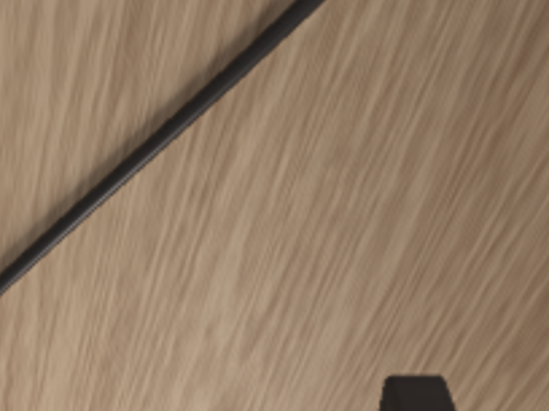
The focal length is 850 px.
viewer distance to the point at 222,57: 17 centimeters
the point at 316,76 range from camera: 17 centimeters
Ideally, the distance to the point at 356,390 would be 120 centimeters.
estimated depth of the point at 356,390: 23 centimeters
